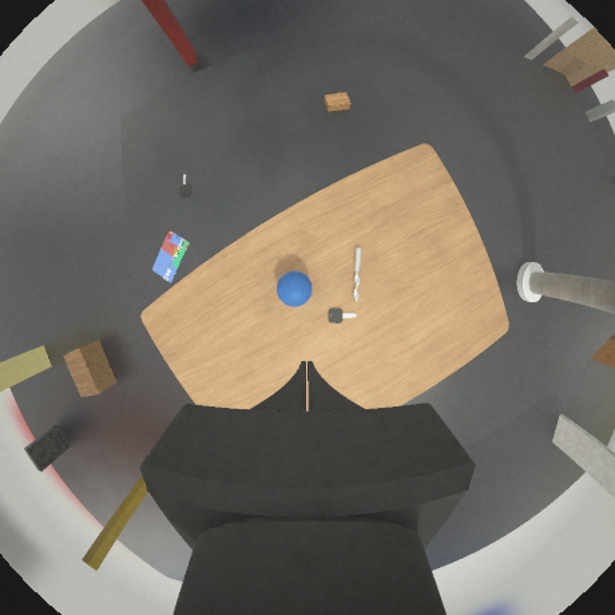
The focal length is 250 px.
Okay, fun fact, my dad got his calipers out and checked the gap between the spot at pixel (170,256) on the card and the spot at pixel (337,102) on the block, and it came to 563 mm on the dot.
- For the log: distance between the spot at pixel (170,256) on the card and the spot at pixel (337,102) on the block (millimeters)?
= 563
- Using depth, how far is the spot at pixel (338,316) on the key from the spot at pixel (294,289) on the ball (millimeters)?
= 137
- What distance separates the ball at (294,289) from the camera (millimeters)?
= 479
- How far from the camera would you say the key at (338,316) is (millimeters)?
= 559
